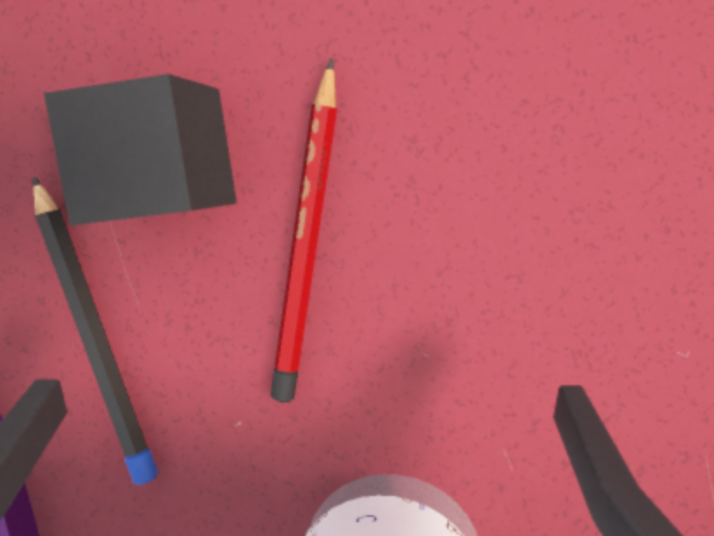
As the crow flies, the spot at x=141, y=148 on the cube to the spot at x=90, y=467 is 121 millimeters.
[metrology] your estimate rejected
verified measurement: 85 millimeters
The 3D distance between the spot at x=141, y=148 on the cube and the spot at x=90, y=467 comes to 85 millimeters.
